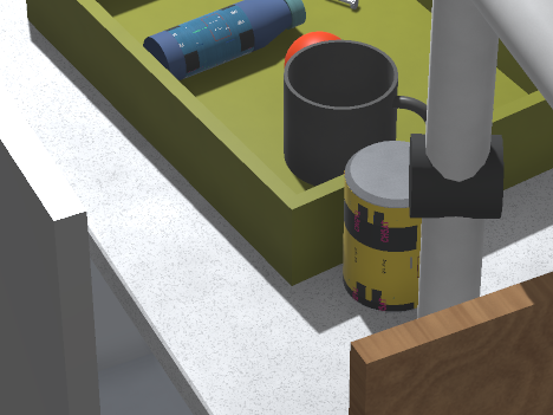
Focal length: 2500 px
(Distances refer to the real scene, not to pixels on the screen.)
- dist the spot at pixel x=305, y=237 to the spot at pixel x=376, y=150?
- 0.09m
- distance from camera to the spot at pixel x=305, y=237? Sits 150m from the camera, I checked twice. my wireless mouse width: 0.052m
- About 1.84m, going by the photo. Is 150m a typo?
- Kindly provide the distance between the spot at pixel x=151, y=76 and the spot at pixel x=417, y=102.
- 0.21m
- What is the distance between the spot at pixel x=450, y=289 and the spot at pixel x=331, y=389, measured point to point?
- 0.14m
